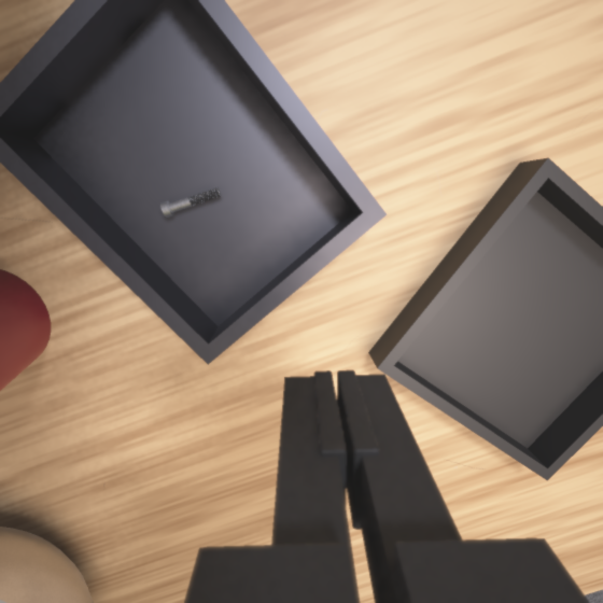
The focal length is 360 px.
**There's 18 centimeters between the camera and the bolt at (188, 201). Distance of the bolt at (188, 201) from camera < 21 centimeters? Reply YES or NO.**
YES

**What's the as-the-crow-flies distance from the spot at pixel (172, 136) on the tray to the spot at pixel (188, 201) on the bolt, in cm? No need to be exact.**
3 centimeters

